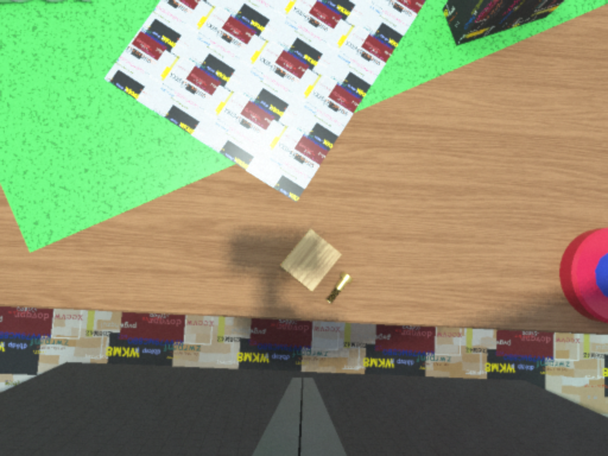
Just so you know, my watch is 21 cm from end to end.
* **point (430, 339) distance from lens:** 123.8 cm
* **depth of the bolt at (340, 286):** 41.1 cm
